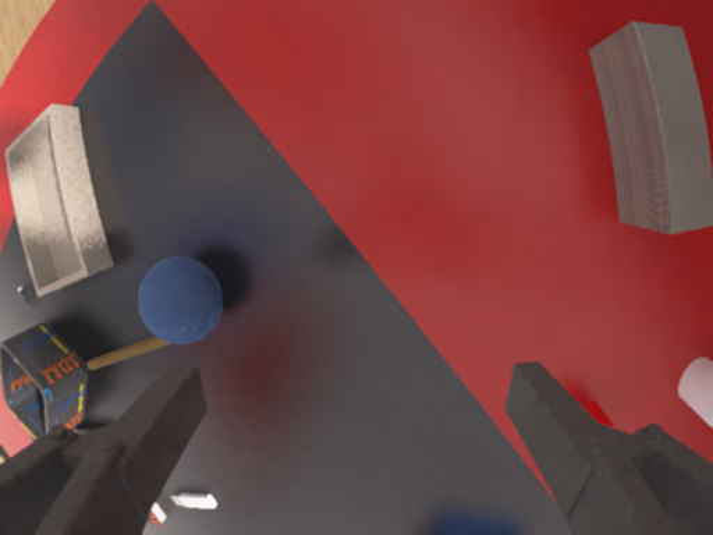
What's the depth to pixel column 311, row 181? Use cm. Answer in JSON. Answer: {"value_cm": 18.7}
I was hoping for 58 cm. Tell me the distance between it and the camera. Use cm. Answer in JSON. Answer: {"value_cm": 18.7}
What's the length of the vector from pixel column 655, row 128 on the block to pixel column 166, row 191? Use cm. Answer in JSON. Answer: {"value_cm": 26.5}
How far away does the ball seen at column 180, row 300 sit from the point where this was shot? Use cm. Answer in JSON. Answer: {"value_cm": 16.5}
